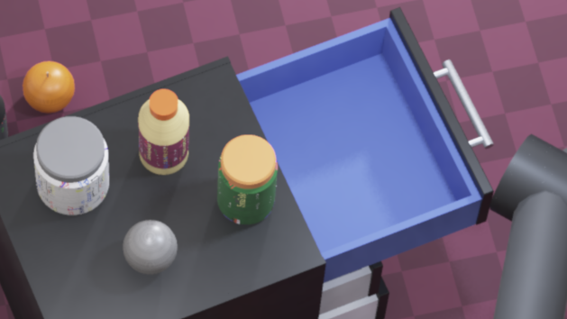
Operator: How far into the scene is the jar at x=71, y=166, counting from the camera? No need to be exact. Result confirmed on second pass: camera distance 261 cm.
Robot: 261 cm
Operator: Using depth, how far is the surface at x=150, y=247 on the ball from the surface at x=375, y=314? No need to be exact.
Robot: About 37 cm
